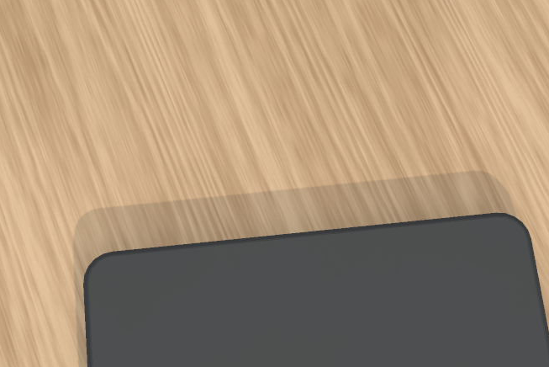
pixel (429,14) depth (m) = 0.379
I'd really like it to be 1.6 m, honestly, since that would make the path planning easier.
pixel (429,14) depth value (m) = 0.379
